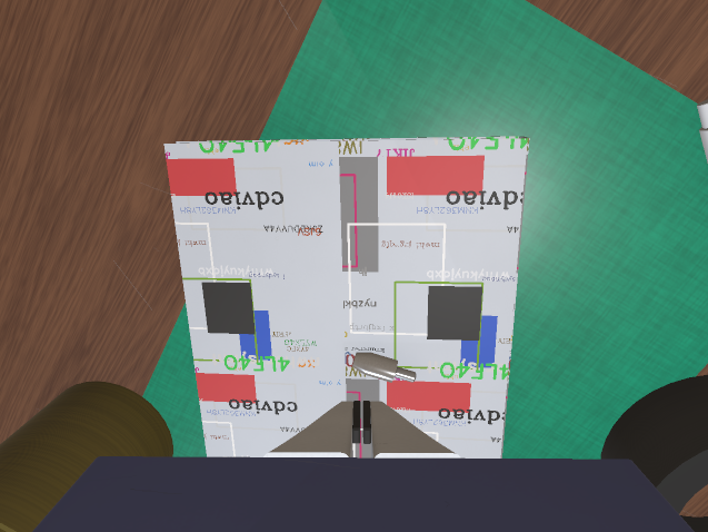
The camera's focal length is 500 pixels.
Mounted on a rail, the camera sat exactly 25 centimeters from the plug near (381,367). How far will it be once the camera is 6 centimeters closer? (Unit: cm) That would be 19 centimeters.
